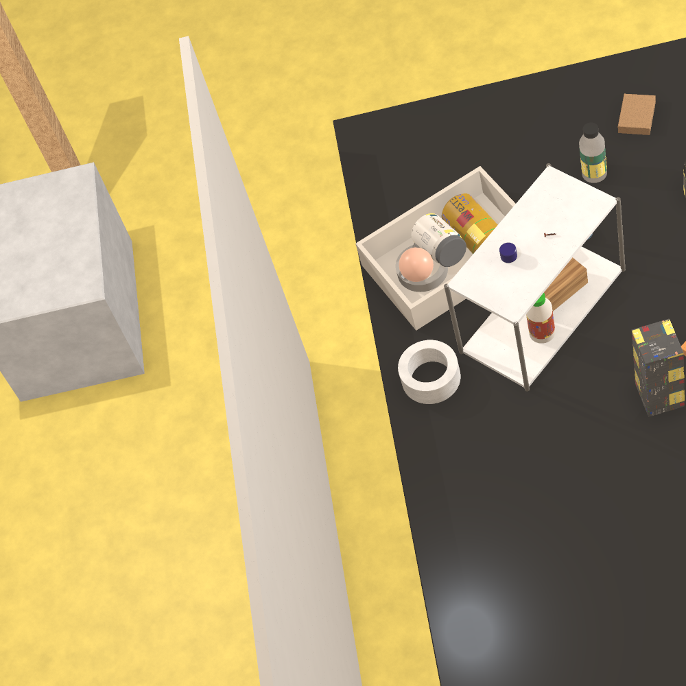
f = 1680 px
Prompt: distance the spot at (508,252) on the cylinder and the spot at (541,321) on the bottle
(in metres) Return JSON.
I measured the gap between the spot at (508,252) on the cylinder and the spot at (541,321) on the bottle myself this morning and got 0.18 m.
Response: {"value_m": 0.18}

